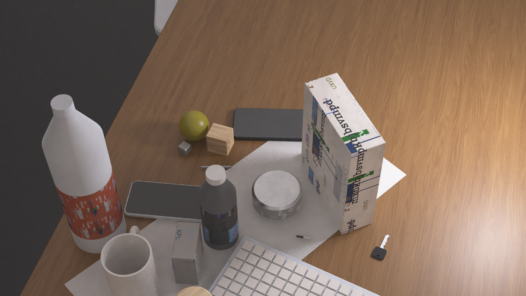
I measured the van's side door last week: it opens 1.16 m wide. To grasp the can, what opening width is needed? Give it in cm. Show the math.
Distance: about 131.5 cm
Endpoints: (251, 195), (301, 195)
Size in the image = 301 - 251 = 50 px
Focal length: about 790 px
Physical size = distance * size in the image / focal length = 131.5 * 50 / 790 = 8.3 cm
